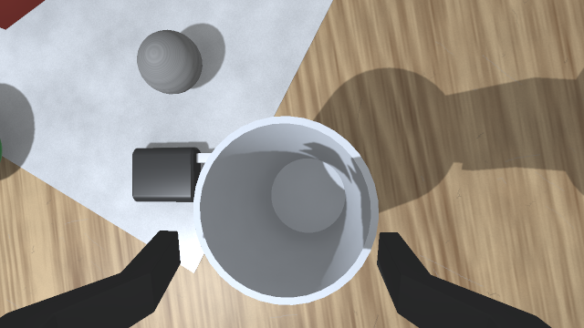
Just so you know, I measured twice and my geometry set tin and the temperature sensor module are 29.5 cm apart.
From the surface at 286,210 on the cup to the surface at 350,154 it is 10.1 cm.
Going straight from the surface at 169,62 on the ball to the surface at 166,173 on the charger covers 7.1 cm.
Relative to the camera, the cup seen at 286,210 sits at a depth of 23.4 cm.
